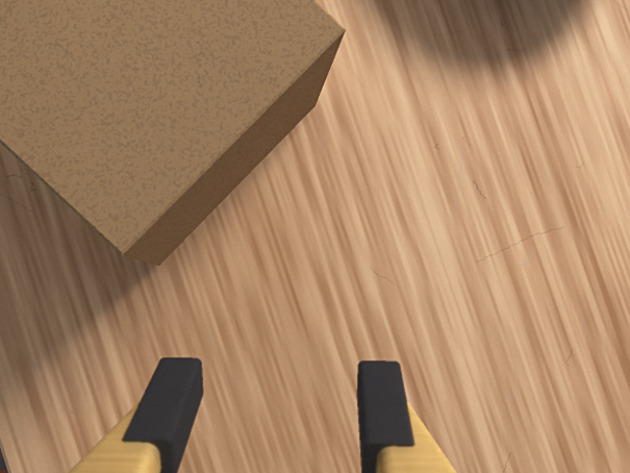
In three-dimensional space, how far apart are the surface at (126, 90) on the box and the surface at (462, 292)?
6.6 inches.

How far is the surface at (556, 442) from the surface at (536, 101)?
6 inches.

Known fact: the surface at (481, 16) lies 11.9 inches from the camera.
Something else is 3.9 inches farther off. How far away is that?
15.8 inches.

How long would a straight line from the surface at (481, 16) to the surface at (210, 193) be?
6.1 inches.

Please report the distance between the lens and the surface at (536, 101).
11.9 inches.

